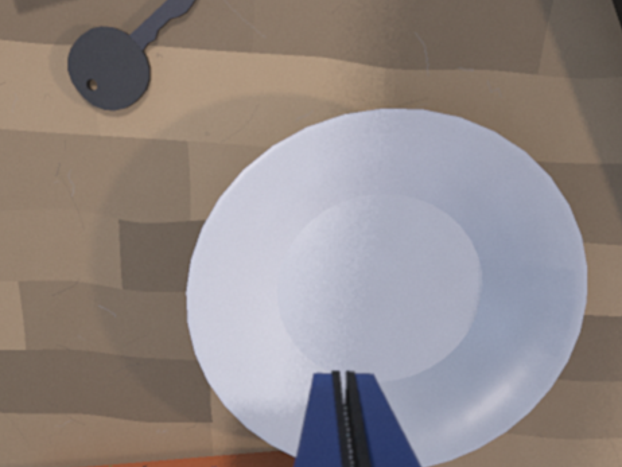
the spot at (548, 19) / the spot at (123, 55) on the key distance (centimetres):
15
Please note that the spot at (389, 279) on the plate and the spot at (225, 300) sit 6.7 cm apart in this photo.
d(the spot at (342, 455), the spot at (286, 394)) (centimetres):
13.6
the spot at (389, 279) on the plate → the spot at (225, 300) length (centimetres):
6.7
